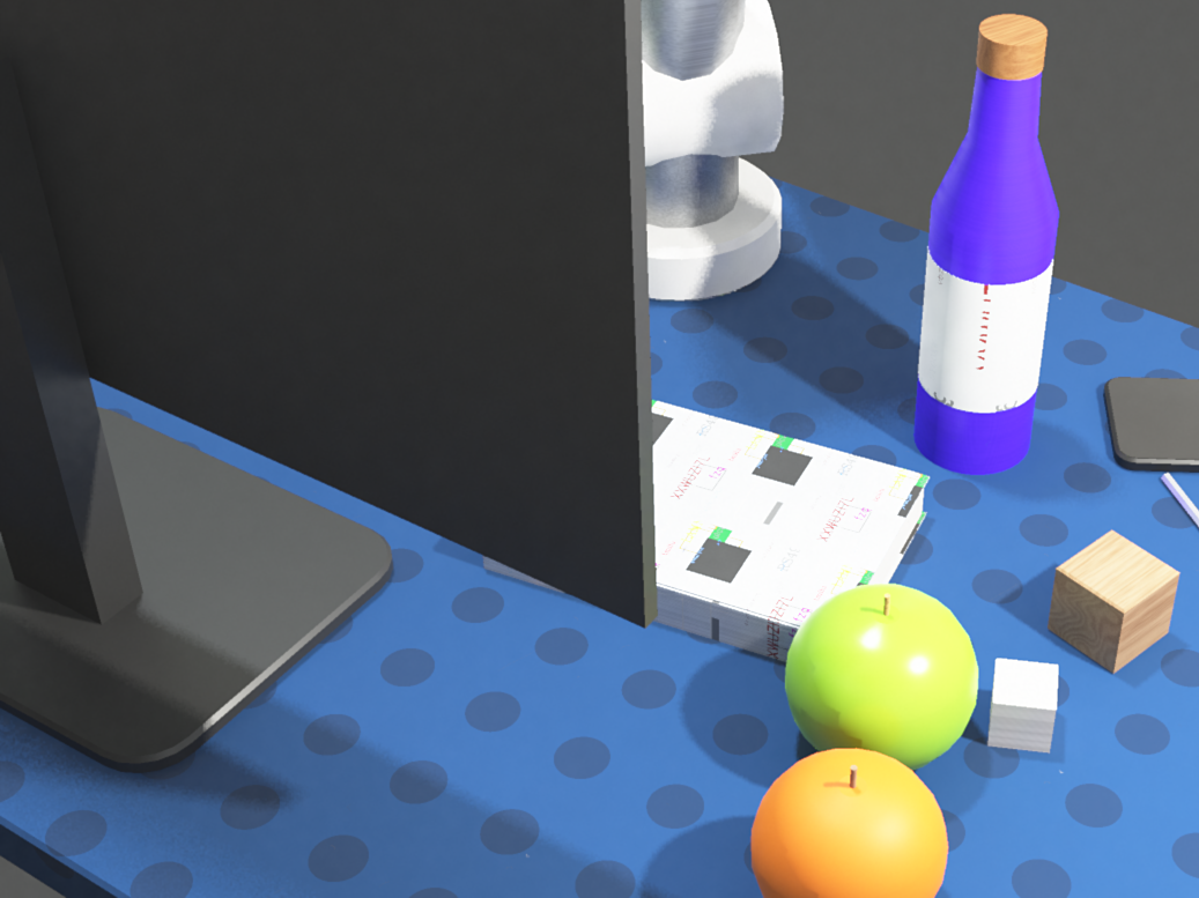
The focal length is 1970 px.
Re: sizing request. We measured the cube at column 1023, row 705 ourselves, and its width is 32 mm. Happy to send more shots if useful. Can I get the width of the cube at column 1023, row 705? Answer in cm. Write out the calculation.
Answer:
Real span ≈ 3.2 cm, as given
So the width is 3.2 cm.
